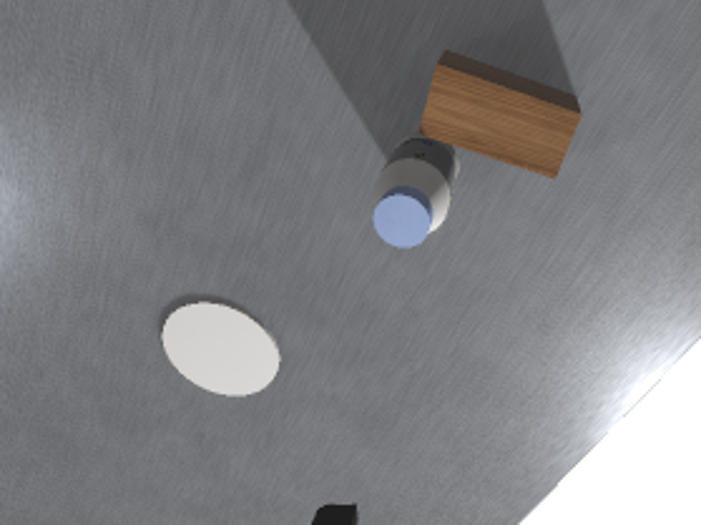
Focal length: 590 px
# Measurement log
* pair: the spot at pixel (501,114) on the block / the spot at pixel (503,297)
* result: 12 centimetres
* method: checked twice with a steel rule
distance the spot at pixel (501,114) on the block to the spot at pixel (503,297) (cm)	12
